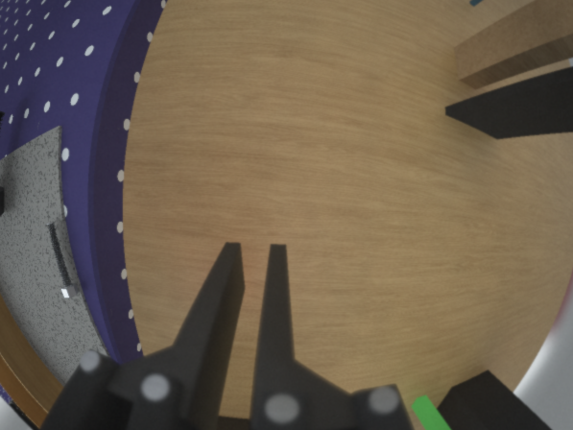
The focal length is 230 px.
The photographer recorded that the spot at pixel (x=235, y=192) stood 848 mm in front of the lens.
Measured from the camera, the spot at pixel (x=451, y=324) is 1045 mm away.
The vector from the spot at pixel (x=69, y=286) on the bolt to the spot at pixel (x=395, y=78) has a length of 1154 mm.
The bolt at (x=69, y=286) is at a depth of 70 mm.
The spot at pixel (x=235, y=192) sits 848 mm from the camera.
